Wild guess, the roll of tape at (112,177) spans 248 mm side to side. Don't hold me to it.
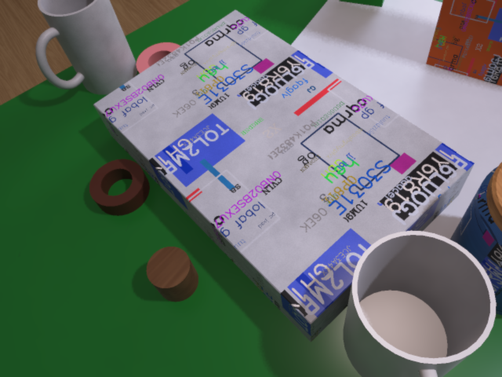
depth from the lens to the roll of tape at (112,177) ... 475 mm.
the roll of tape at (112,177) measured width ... 54 mm.
